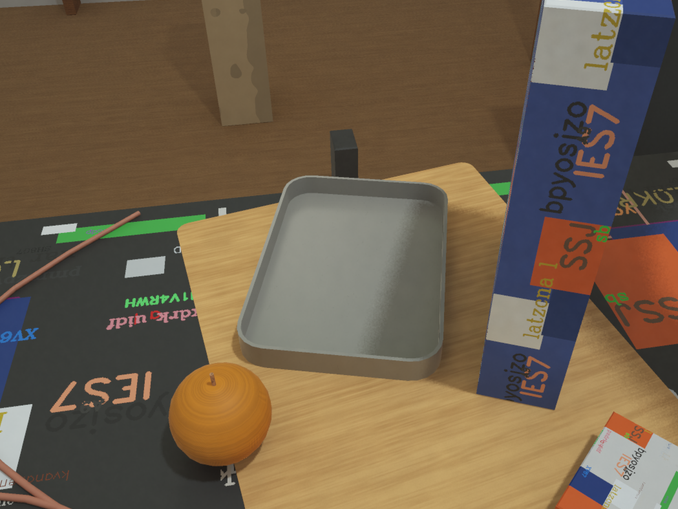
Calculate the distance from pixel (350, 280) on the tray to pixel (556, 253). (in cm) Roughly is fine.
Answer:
22 cm
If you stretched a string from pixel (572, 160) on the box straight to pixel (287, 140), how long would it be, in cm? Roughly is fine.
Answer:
220 cm
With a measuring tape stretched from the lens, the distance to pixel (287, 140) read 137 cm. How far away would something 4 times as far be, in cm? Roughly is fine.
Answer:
548 cm
